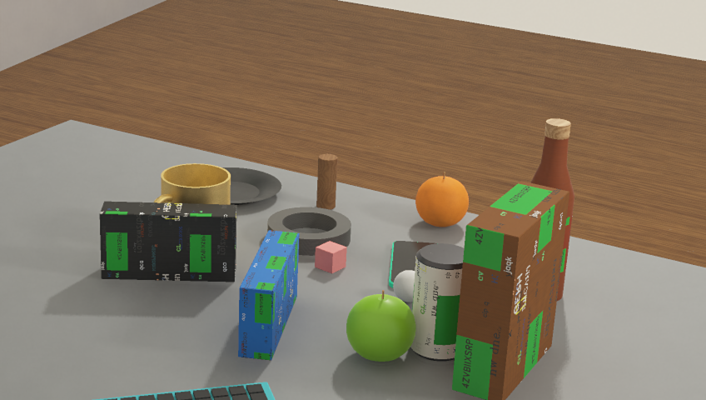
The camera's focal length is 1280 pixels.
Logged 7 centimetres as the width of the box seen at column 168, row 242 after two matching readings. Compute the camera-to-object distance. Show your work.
Physical span ≈ 7.0 cm (your figure)
Opposite edges: (167, 280), (168, 203)
Span in pixels = sqrt((168 - 167)^2 + (280 - 203)^2) = 77 px
Distance from the camera = focal length * physical span / span in pixels = 1280 * 7.0 / 77 = 116.4 cm
